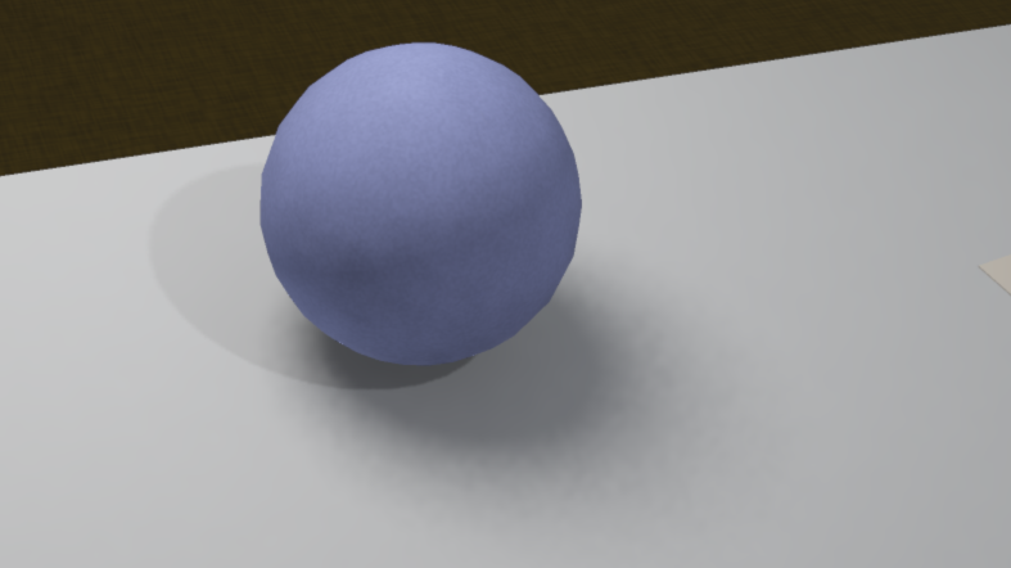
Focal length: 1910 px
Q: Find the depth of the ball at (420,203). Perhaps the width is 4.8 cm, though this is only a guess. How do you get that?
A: Real size ~ 5.5 cm
Opposite edges: (261, 203), (581, 203)
Size in the image = 581 - 261 = 320 px
Distance from the camera = focal length * real size / size in the image = 1910 * 5.5 / 320 = 32.8 cm
